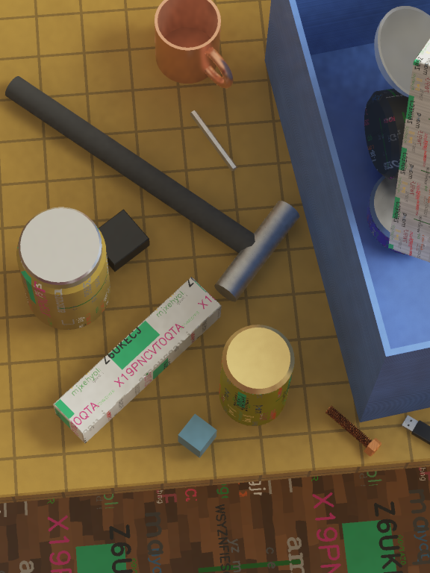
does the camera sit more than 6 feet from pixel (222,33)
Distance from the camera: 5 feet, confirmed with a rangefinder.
no
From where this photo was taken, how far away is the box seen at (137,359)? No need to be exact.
approximately 5 feet
